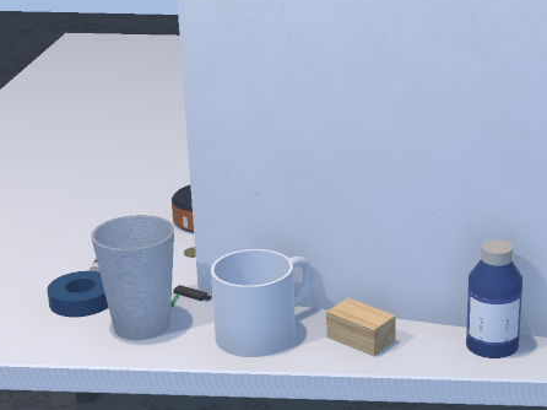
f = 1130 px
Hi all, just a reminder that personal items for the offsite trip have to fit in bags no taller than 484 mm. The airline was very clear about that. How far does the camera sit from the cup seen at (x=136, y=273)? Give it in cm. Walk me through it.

True span ~ 12.5 cm
Edge pixels: (132, 215), (132, 339)
Span in pixels = 339 - 215 = 124 px
Distance from the camera = focal length * true span / span in pixels = 1130 * 12.5 / 124 = 113.9 cm
